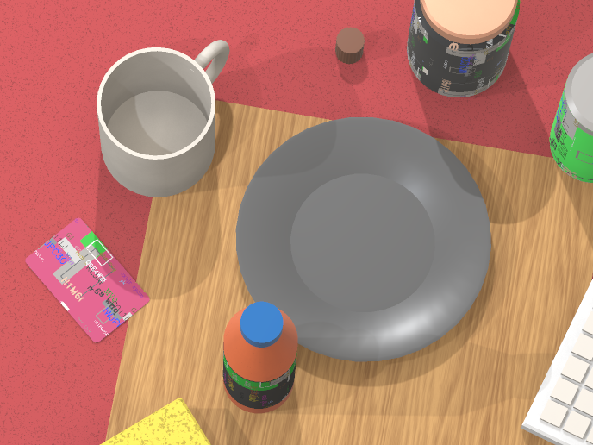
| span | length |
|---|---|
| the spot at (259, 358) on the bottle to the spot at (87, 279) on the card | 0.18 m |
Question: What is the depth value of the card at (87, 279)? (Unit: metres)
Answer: 2.09

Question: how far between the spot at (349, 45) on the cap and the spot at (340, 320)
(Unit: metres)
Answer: 0.19

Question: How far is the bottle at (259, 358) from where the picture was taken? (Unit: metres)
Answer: 1.96

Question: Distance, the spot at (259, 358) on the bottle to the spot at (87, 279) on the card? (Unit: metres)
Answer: 0.18

